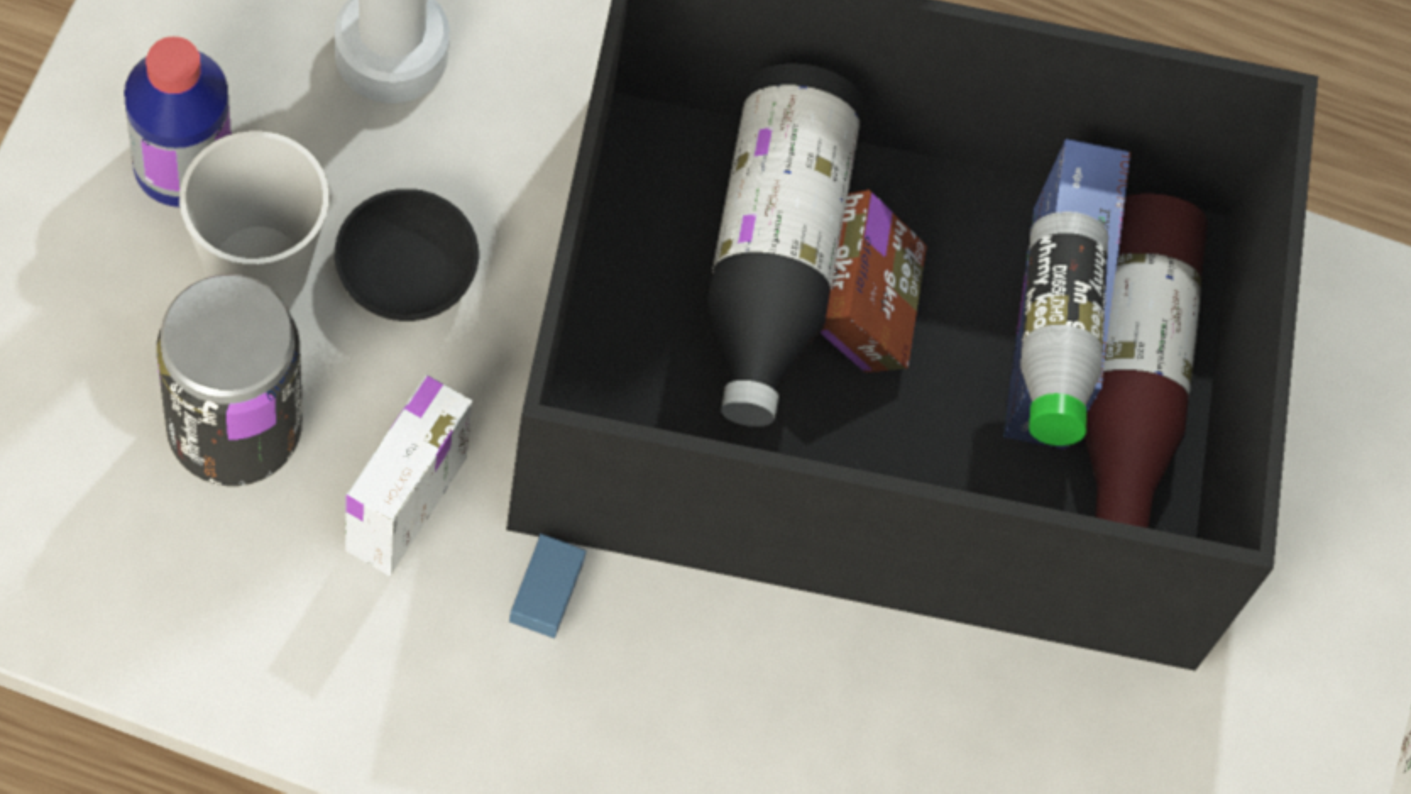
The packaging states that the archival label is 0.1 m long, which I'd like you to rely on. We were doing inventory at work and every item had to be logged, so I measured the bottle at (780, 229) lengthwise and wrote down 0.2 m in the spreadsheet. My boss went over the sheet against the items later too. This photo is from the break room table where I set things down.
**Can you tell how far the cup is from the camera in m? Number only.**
1.7

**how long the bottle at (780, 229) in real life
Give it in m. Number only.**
0.2

